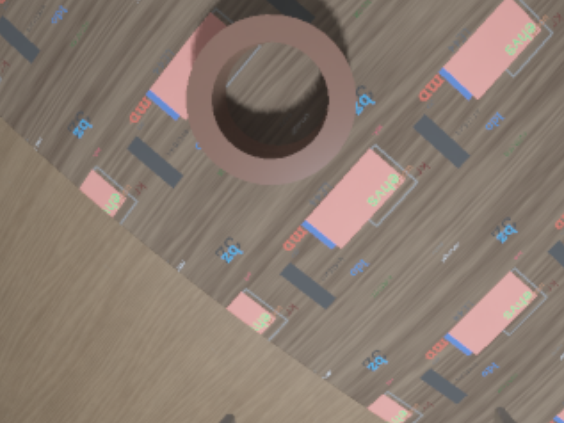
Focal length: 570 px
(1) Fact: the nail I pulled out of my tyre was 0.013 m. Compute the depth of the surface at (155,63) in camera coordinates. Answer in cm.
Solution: 40.6 centimeters from the camera.
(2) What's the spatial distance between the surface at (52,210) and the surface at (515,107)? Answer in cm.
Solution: 100.6 centimeters
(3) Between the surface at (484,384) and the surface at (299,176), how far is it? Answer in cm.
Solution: That's roughly 25.9 centimeters.
